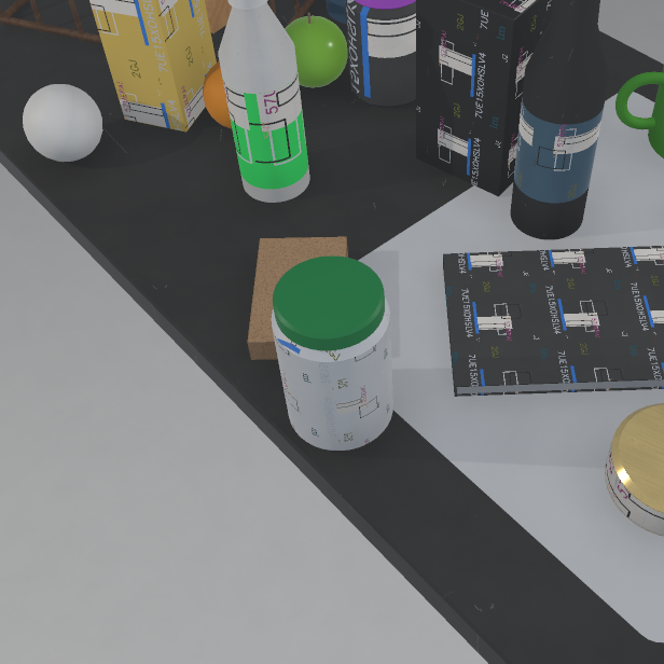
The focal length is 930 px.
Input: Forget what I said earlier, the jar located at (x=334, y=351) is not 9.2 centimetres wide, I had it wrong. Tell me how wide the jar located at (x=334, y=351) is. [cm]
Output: Roughly 7 cm.
